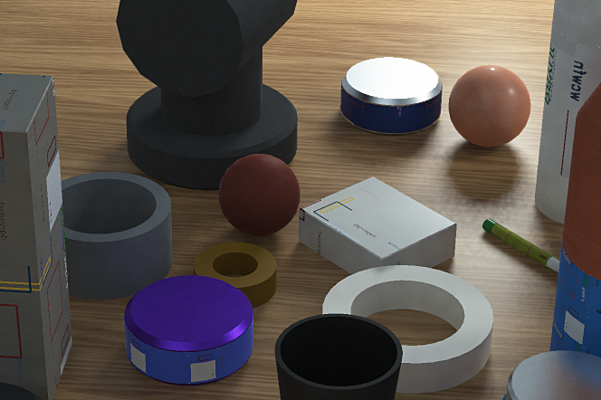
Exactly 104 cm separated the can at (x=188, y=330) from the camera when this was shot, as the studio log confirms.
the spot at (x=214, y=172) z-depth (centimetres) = 125
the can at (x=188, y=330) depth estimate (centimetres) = 104
